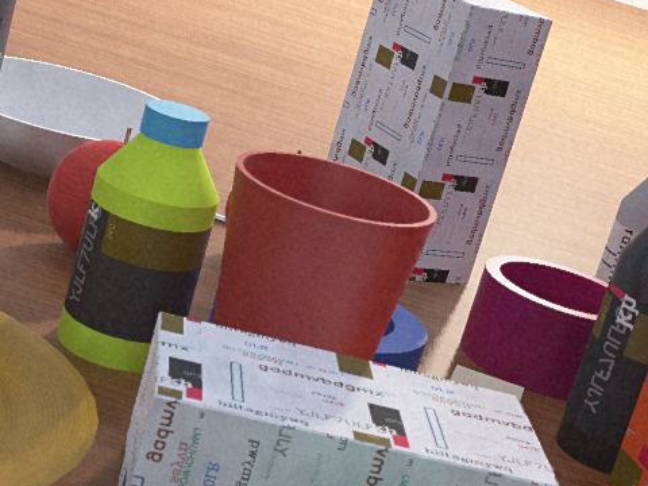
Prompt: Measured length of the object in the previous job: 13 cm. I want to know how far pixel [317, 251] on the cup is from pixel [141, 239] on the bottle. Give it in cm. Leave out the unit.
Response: 9.7

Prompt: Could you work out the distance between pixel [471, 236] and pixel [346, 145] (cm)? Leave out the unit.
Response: 10

